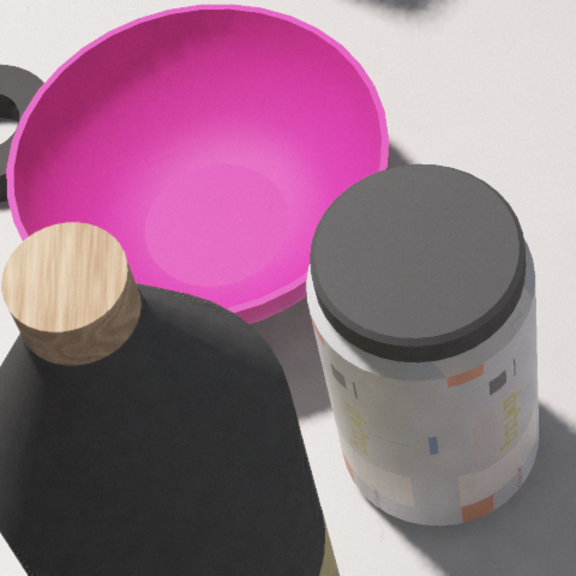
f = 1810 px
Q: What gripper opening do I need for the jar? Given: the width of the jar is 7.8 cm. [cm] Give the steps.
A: Actual size = 7.8 cm (given)
No estimate is needed, so the answer is 7.8 cm.
